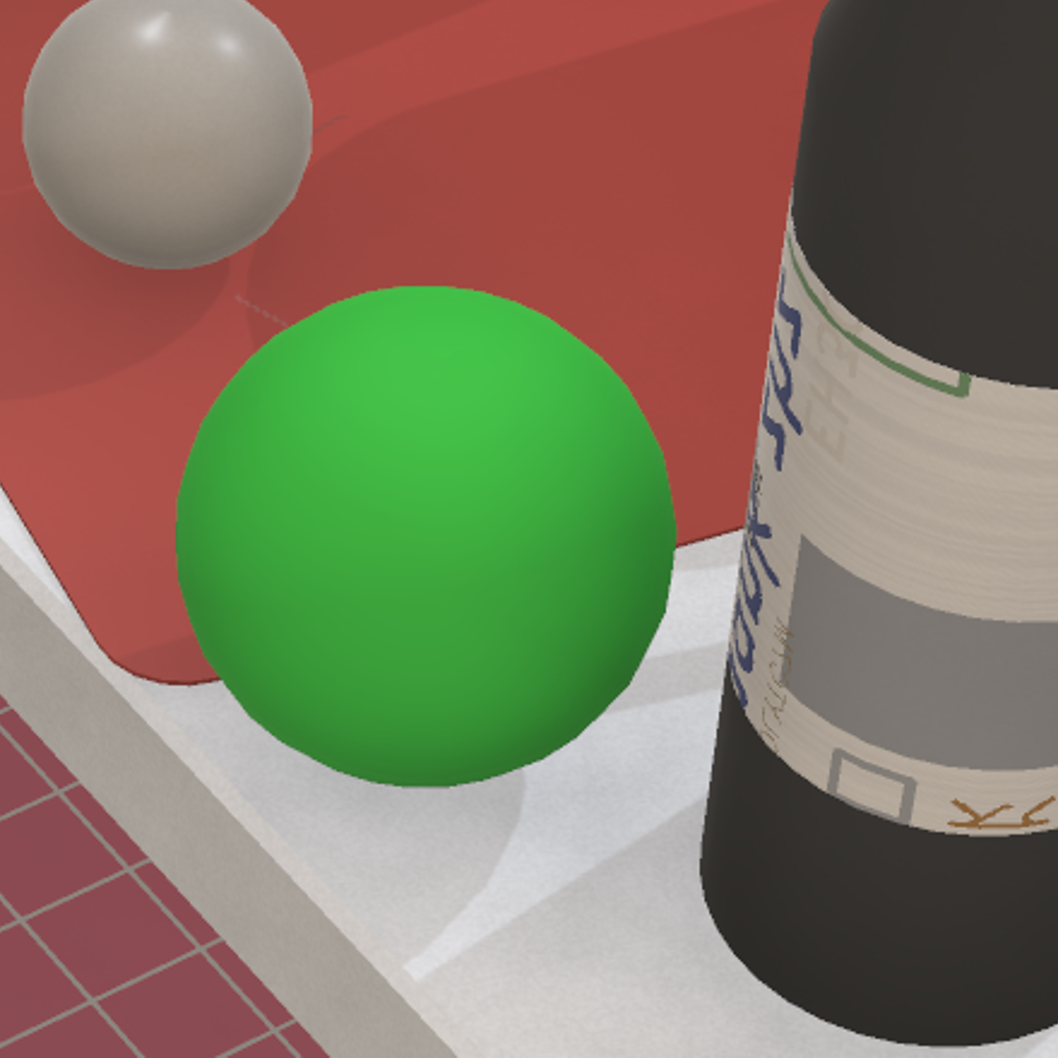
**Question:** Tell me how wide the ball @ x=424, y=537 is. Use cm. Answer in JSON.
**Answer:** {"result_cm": 6.5}

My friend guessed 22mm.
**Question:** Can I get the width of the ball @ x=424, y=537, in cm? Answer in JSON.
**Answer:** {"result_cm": 6.5}

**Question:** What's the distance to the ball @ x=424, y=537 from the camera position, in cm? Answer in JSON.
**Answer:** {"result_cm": 71.2}

